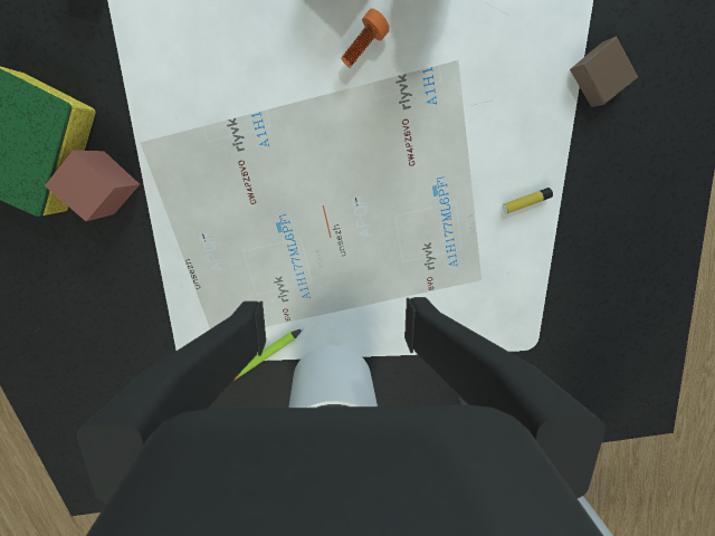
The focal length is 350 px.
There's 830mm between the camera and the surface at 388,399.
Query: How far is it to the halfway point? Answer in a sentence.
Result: Going by the figure you gave, it's 415mm.
